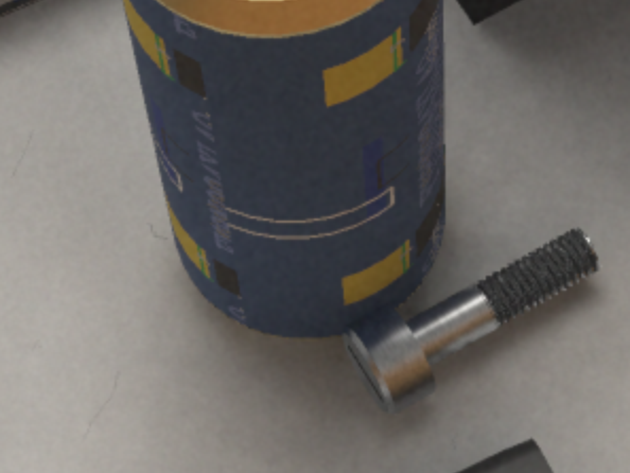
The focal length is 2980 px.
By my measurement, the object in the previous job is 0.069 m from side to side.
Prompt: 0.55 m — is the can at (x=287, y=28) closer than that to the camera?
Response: yes

